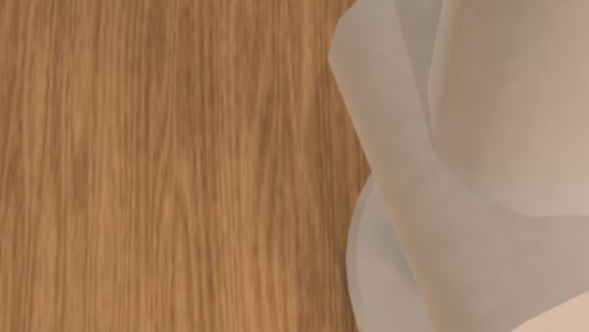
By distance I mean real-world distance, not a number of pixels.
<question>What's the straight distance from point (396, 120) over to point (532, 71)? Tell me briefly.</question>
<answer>Straight line: 10 centimetres.</answer>
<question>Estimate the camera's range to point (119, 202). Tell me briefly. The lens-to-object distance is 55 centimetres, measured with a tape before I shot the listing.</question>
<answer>55 centimetres.</answer>
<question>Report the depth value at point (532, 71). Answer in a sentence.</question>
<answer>That's 29 centimetres.</answer>
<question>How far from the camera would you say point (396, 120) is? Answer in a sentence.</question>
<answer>That's 38 centimetres.</answer>
